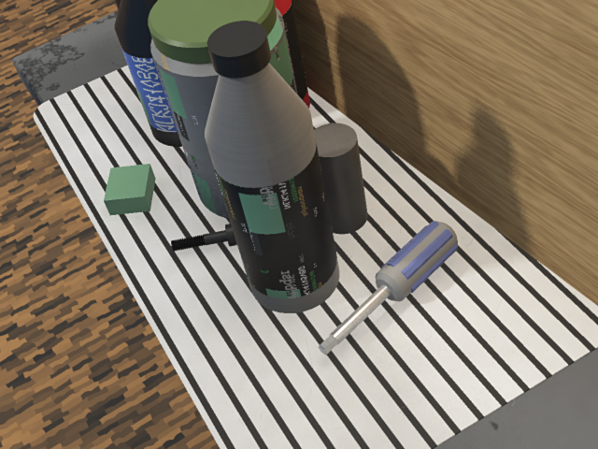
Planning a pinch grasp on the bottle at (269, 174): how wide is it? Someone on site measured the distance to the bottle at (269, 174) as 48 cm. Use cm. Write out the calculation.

Depth ≈ 48.0 cm (as stated)
Opposite edges: (217, 181), (317, 152)
Size in pixels = √((317 - 217)² + (181 - 152)²) = 104 px
Focal length ≈ 880 px
True size = depth × size in pixels / focal length = 48.0 × 104 / 880 = 5.7 cm
